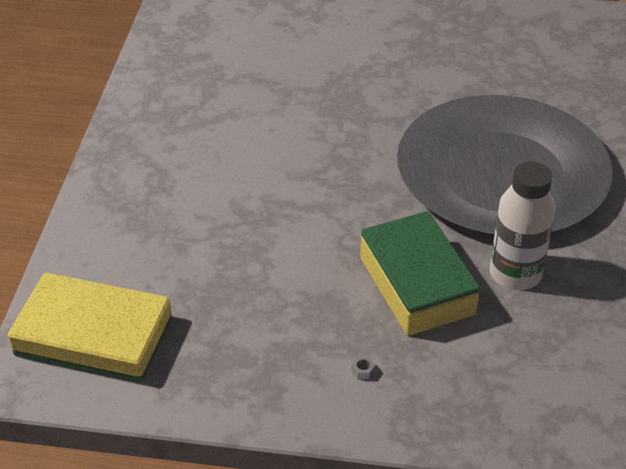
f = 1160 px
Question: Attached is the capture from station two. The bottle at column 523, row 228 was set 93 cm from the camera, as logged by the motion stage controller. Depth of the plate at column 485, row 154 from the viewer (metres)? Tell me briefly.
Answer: 1.099 m.

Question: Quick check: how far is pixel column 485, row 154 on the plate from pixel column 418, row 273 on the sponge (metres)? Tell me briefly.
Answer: 0.202 m

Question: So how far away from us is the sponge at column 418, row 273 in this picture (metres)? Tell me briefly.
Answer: It's 0.947 m away.

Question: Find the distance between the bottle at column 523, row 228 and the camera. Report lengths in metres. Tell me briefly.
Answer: That's given as 0.93 m.

